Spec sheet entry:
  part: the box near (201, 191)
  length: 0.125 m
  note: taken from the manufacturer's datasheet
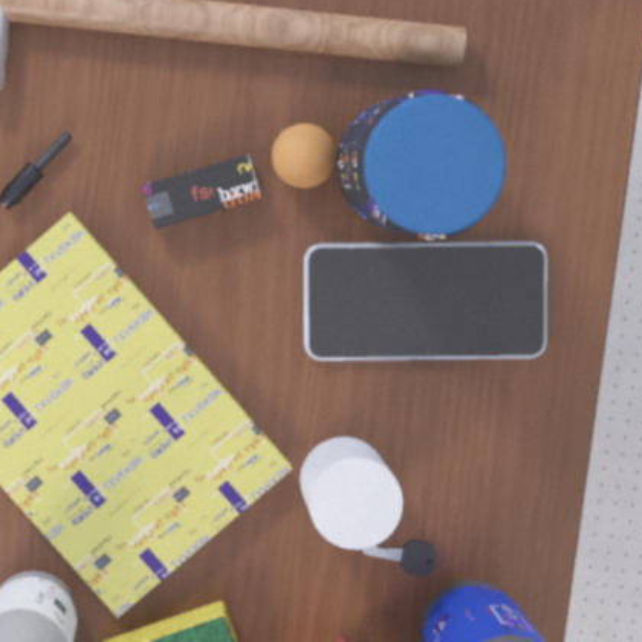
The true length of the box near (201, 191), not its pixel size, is 0.125 m.
